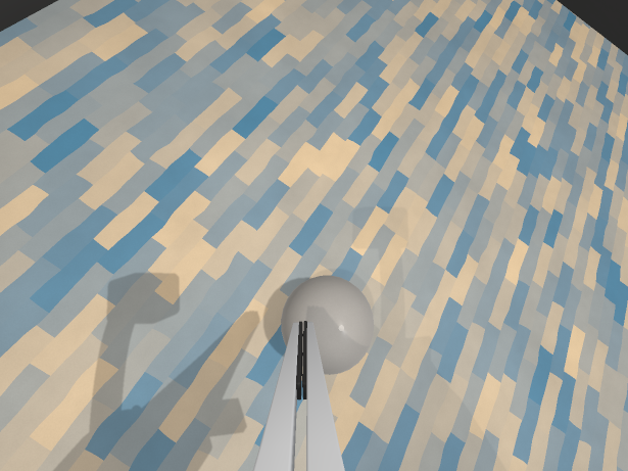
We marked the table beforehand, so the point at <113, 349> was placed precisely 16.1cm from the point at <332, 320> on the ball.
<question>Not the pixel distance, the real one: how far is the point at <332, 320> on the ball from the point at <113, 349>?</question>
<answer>16.1cm</answer>
